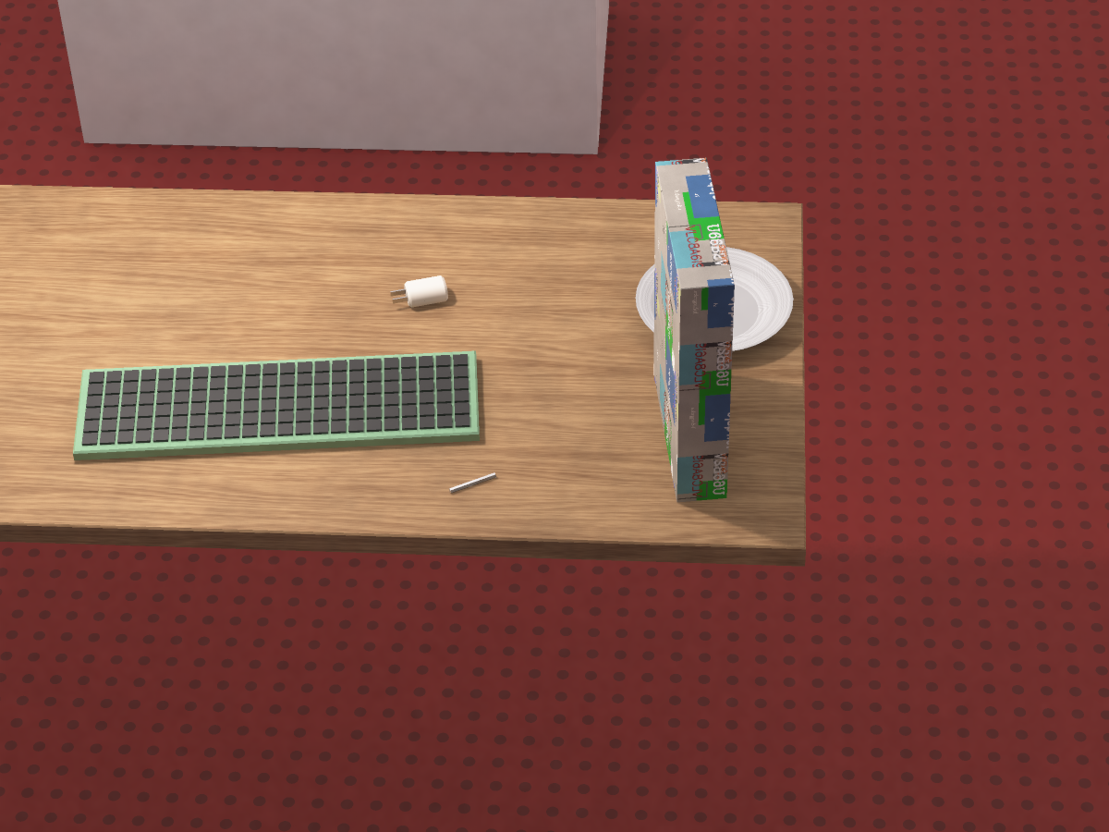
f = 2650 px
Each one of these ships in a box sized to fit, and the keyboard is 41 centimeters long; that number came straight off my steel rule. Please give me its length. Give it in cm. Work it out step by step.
True span = 41.0 cm (given)
No estimate is needed, so the answer is 41.0 cm.
